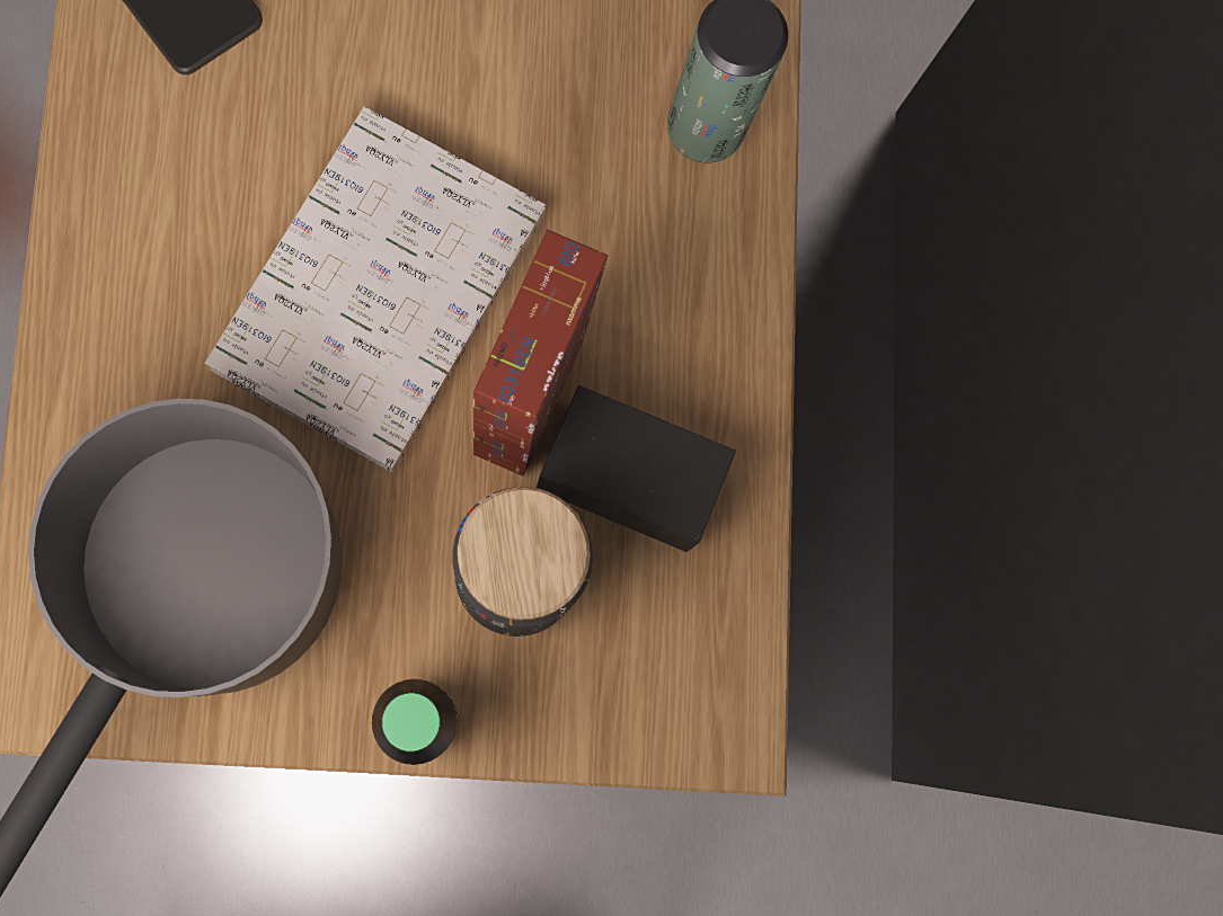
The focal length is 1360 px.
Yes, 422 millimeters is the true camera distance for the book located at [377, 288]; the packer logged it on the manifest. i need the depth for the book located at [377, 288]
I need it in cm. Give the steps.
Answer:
Depth ≈ 42.2 cm (your figure)
There's nothing to calculate: the depth is 42.2 cm.
